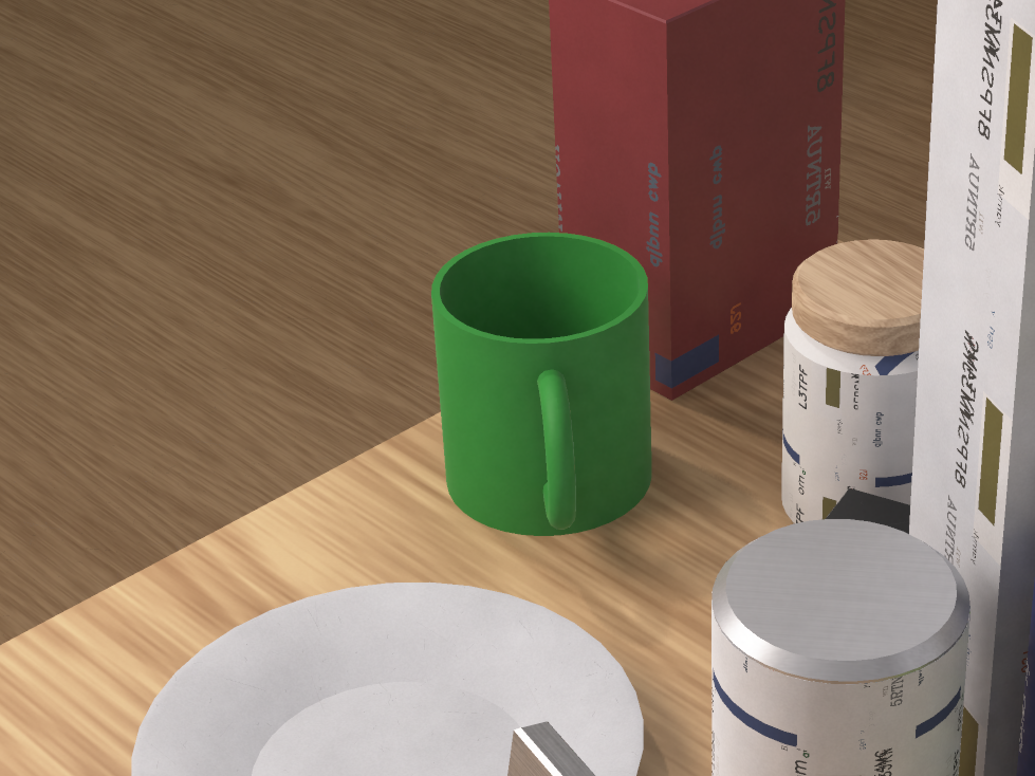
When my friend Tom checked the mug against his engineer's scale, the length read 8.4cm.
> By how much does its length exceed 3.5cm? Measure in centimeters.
That comes to 4.9cm.
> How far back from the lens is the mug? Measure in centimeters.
It's 61.9cm away.
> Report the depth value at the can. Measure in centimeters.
49cm from the camera.
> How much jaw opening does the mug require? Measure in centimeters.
5.7cm
